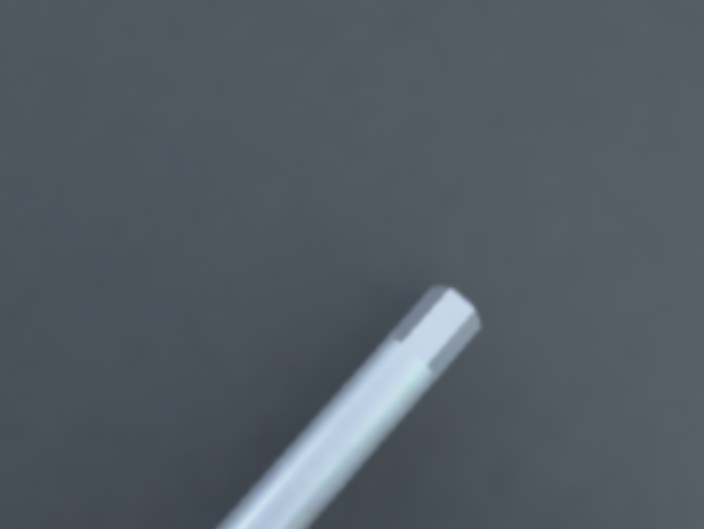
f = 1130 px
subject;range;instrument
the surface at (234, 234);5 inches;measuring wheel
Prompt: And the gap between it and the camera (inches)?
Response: That's 5 inches.

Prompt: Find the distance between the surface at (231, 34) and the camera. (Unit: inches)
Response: 5 inches from the camera.

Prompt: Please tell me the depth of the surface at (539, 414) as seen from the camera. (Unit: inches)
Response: Depth: 5 inches.

